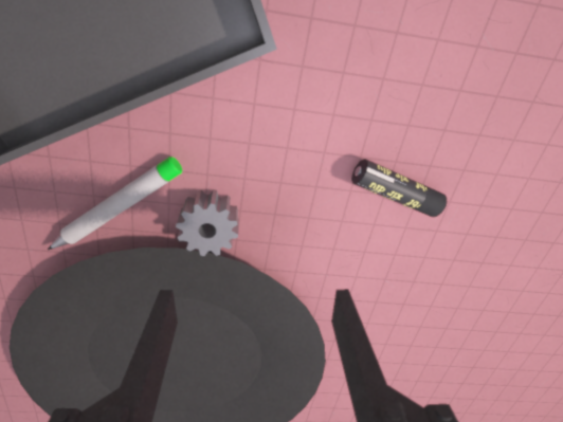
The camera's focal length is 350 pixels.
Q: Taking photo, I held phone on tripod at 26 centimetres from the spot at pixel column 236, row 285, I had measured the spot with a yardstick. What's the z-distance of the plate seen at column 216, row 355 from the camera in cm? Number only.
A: 30.7
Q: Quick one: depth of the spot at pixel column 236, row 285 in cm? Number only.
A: 26
